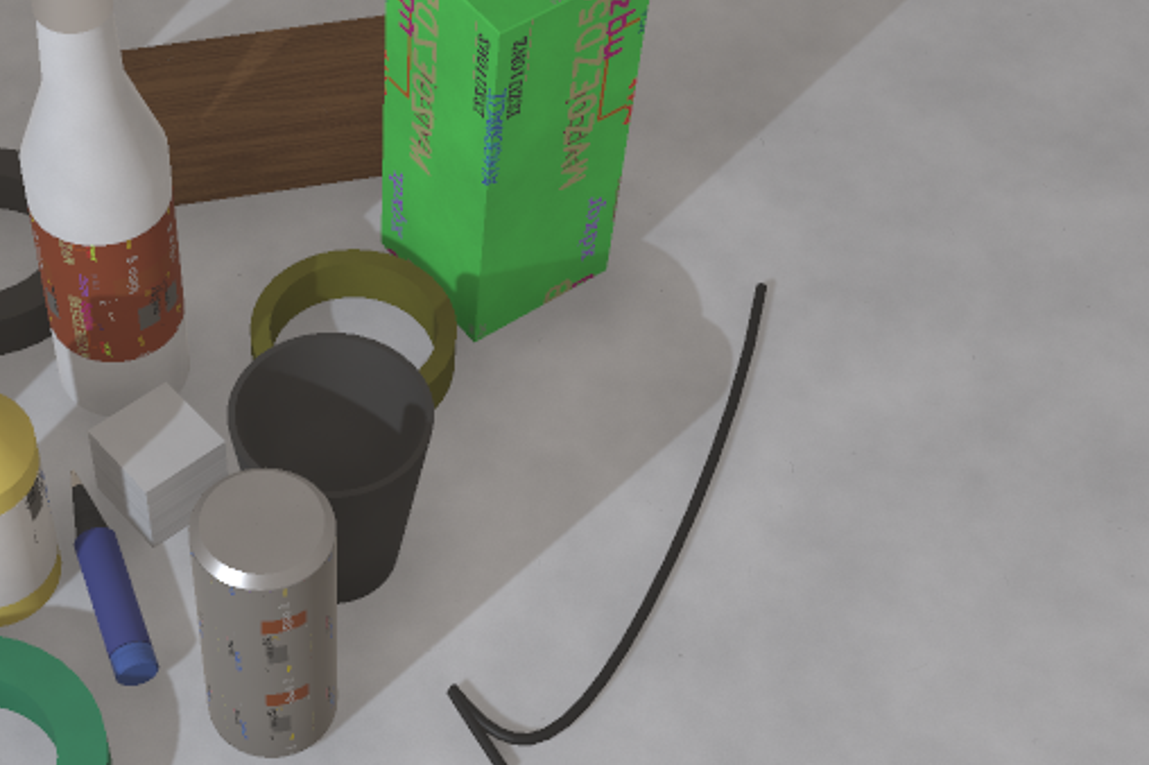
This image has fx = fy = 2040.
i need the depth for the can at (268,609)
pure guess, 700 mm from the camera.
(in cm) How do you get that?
Actual span ≈ 5.1 cm
Edges: (197, 613), (335, 613)
Span in pixels = 335 - 197 = 138 px
Depth = focal length * actual span / span in pixels = 2040 * 5.1 / 138 = 75.4 cm
